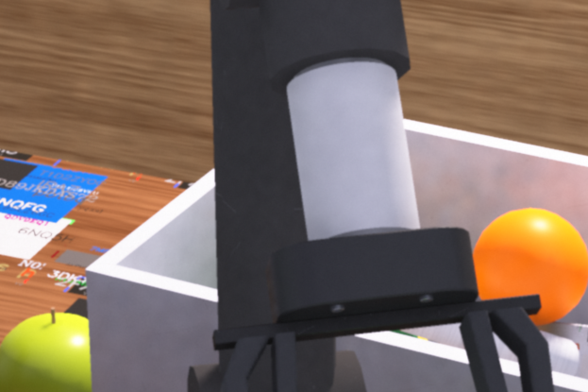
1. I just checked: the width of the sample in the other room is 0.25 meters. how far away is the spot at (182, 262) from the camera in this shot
That's 1.56 meters.
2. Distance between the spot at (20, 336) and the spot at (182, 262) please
Roughly 0.13 meters.
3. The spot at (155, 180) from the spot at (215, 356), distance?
It's about 0.53 meters.
